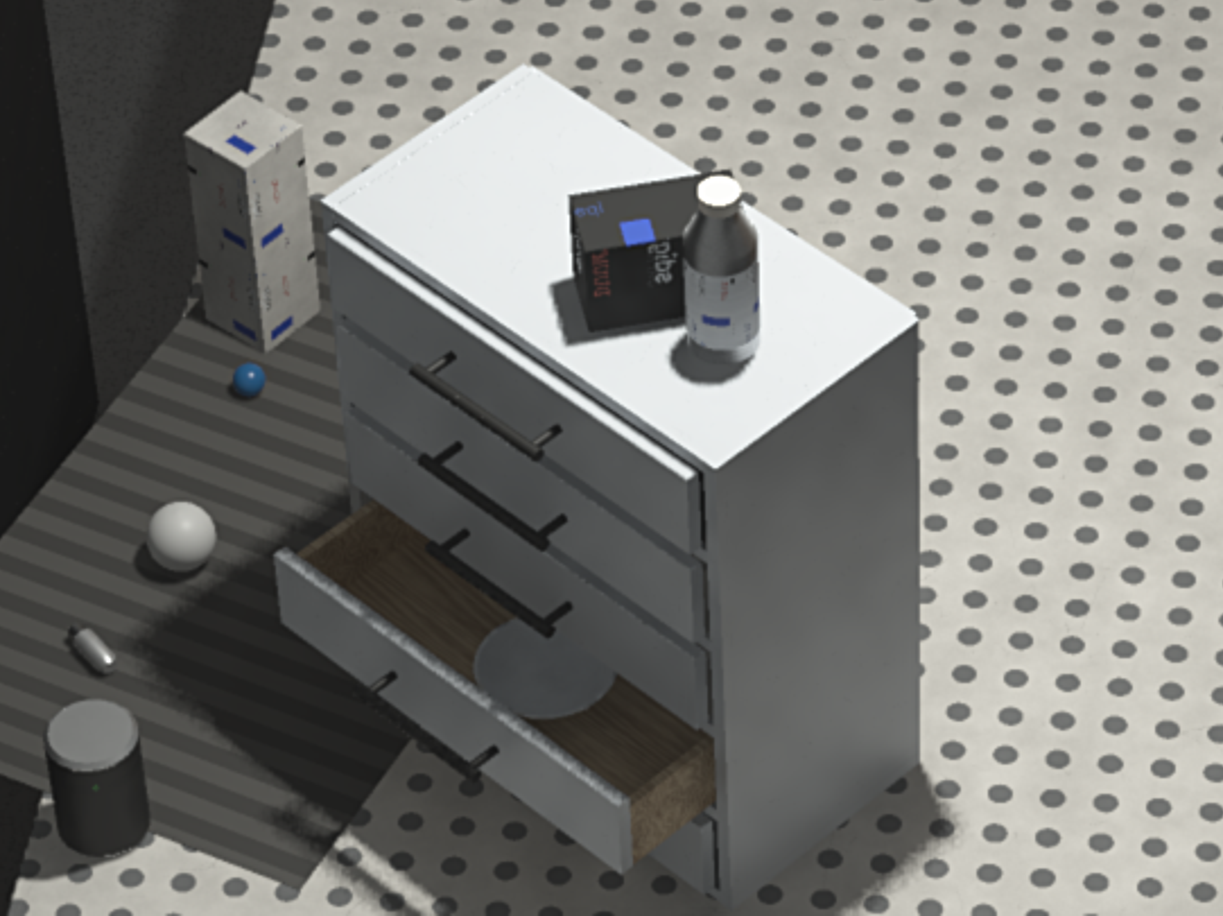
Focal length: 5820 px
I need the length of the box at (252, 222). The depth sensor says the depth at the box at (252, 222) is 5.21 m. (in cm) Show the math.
Depth = 521.0 cm, as given
Edges: (239, 93), (265, 355)
Size in the image = √((265 - 239)² + (355 - 93)²) = 263 px
Actual size = depth · size in the image / focal length = 521.0 · 263 / 5820 = 23.5 cm
